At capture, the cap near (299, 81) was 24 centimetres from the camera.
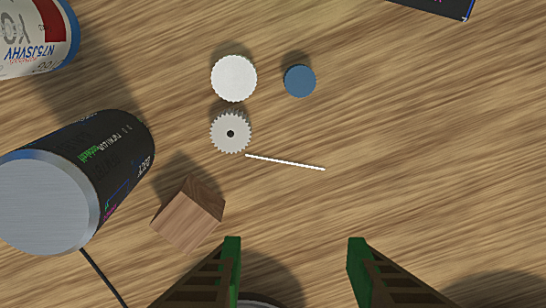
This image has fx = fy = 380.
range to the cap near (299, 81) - 24 centimetres
